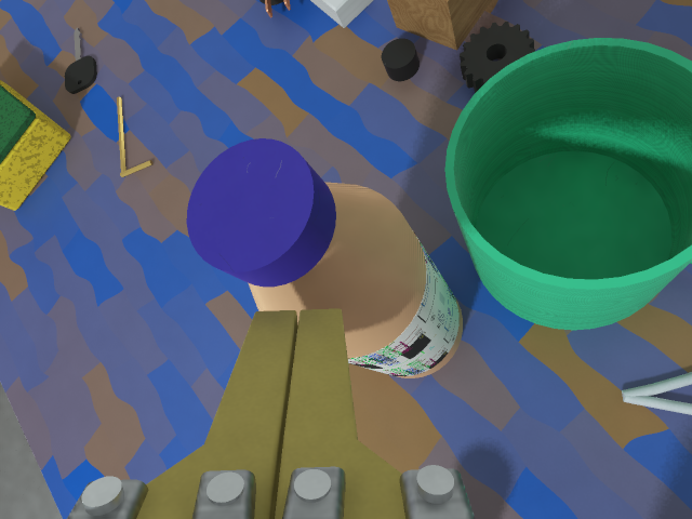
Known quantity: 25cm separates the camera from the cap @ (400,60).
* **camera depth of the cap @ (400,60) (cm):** 25
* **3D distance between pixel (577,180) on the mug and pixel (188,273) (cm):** 19.4
